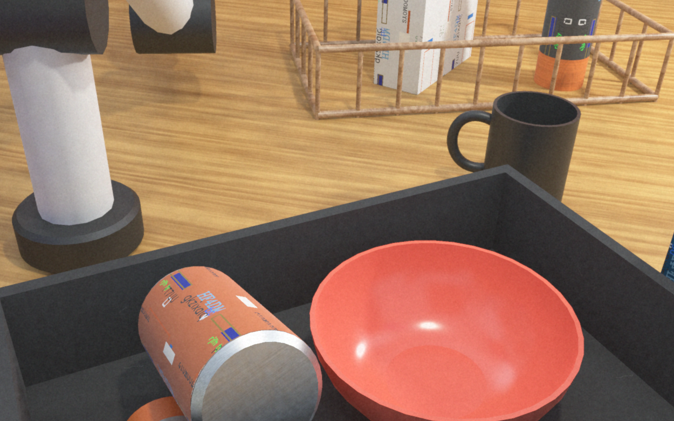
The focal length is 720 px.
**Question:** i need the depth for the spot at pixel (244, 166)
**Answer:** About 0.705 m

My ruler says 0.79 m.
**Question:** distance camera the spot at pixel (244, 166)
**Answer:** 0.79 m

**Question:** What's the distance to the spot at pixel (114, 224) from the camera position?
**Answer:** About 0.618 m

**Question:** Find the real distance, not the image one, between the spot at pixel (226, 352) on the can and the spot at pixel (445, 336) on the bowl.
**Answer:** About 0.234 m

